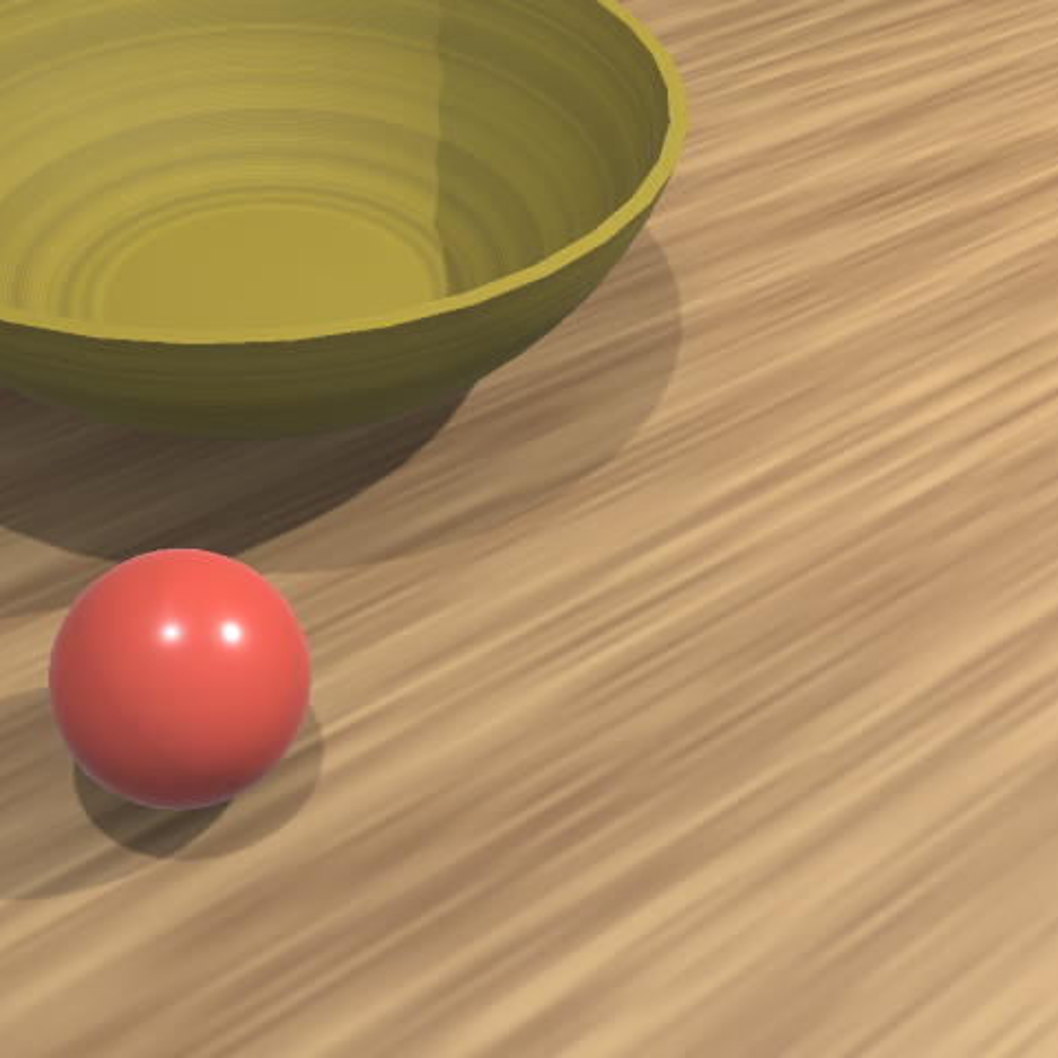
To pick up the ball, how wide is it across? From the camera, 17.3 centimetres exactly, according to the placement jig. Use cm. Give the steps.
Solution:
Distance = 17.3 cm (given)
Opposite edges: (49, 678), (309, 678)
Size in the image = 309 - 49 = 260 px
Focal length: about 1420 px
True size = distance * size in the image / focal length = 17.3 * 260 / 1420 = 3.2 cm
